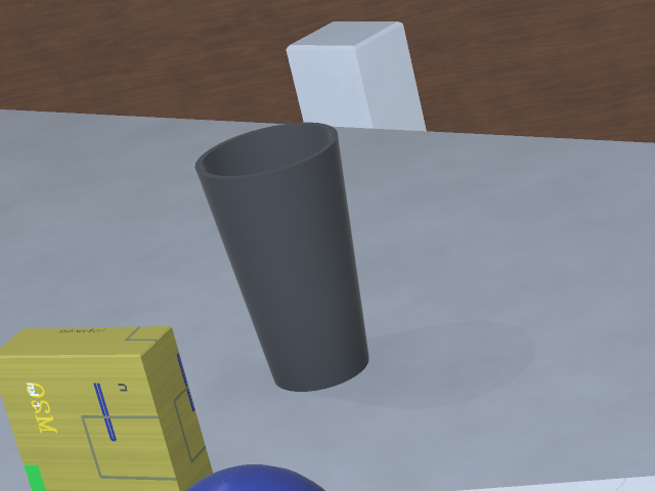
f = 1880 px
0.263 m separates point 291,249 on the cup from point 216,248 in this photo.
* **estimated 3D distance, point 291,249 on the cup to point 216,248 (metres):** 0.263
